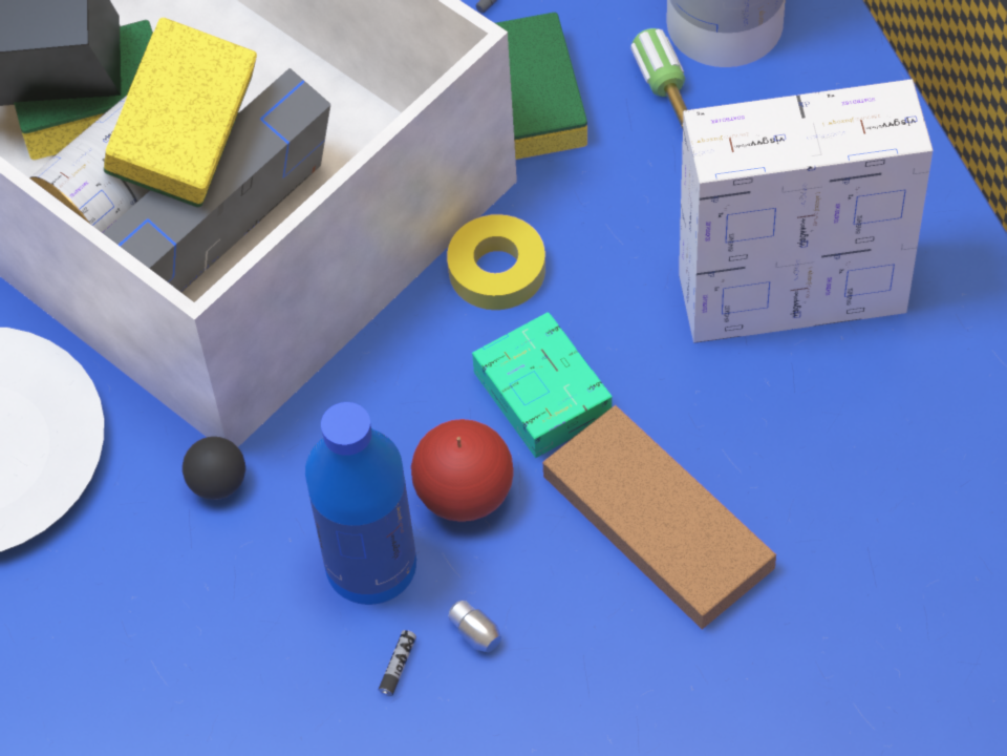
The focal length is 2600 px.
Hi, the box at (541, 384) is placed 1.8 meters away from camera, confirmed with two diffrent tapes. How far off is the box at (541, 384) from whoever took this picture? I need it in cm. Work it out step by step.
Depth = 180.0 cm (as stated)
No estimate is needed, so the answer is 180.0 cm.
